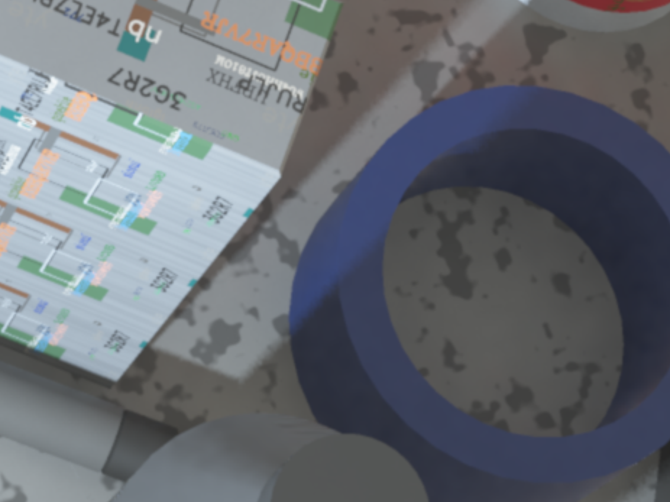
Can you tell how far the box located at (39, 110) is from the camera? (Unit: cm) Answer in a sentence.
The range from the camera to the box located at (39, 110) is 69.3 centimetres.

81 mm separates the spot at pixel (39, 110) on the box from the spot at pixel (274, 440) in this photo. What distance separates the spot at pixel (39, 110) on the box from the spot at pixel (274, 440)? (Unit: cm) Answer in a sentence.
Measured in 3D, the distance from the spot at pixel (39, 110) on the box to the spot at pixel (274, 440) is 8.1 centimetres.

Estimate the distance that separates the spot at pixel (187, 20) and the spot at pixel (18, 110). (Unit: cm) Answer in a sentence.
A straight line from the spot at pixel (187, 20) to the spot at pixel (18, 110) would be 4 centimetres long.

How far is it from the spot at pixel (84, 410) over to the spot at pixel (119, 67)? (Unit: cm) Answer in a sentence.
The Euclidean distance from the spot at pixel (84, 410) to the spot at pixel (119, 67) measures 16.5 centimetres.

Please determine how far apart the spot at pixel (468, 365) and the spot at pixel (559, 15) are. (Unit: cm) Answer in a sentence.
The spot at pixel (468, 365) and the spot at pixel (559, 15) are 9.7 centimetres apart.

